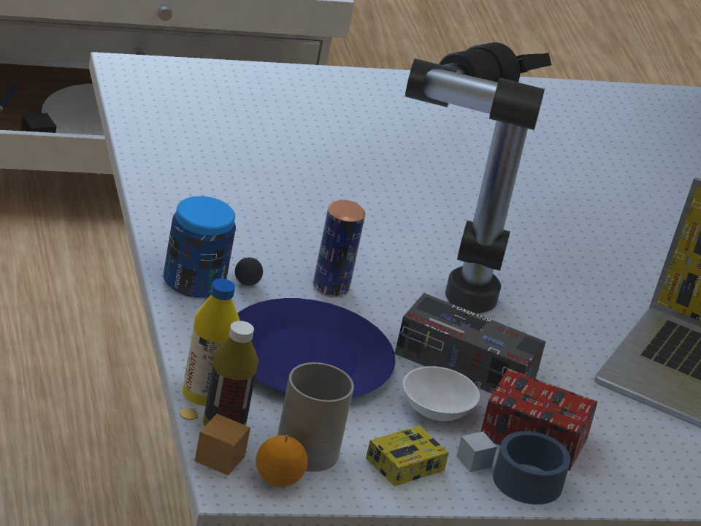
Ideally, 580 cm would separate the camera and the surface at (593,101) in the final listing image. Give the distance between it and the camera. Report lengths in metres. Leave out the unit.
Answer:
4.4
